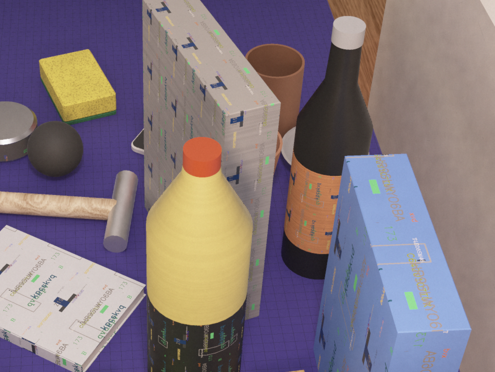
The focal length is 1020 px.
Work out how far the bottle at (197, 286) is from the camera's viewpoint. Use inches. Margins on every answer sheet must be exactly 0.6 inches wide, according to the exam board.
32.5 inches
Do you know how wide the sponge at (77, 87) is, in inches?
3.2 inches
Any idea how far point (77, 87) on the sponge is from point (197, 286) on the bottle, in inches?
21.5 inches
